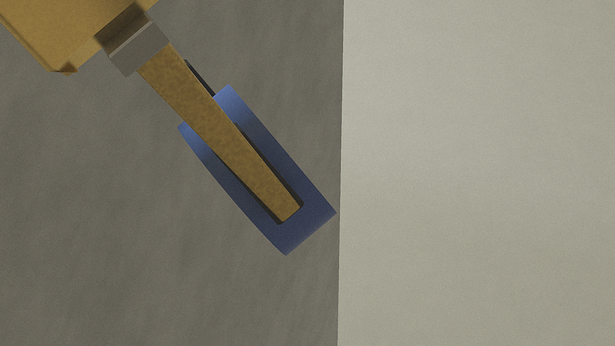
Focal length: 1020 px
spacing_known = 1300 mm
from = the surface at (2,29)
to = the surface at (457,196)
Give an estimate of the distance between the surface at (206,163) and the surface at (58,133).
It comes to 242 mm.
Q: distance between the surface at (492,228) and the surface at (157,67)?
I get 1430 mm.
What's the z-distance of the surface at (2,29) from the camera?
428 mm.
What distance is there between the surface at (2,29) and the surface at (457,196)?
Straight line: 1300 mm.
